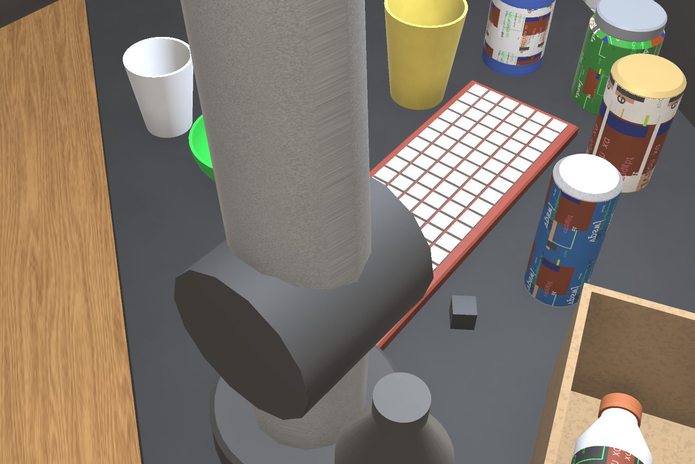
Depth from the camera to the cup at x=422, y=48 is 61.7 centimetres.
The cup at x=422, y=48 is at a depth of 61.7 centimetres.
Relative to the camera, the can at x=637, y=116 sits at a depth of 55.3 centimetres.
